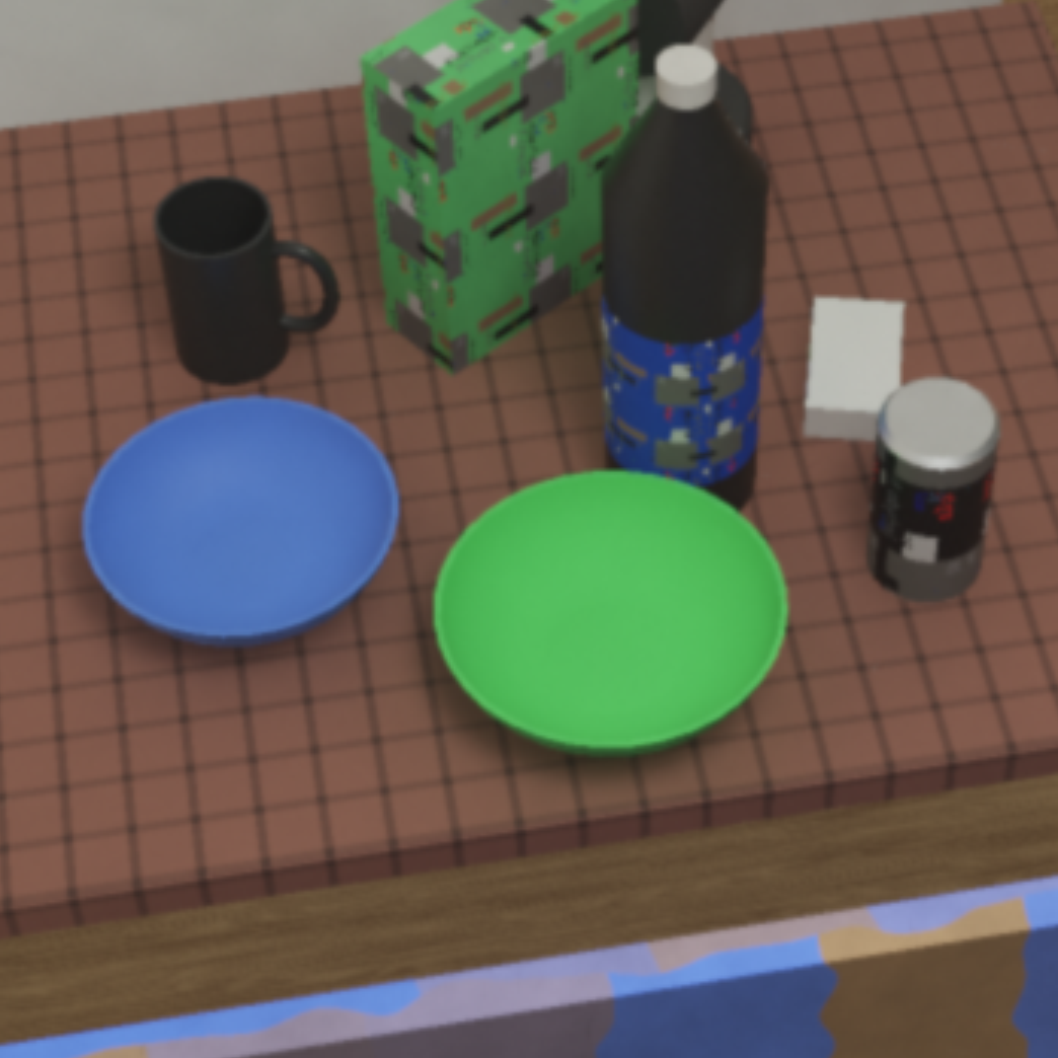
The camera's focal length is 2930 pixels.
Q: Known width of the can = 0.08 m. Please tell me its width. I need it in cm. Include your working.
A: True size = 8.0 cm (given)
No estimate is needed, so the answer is 8.0 cm.
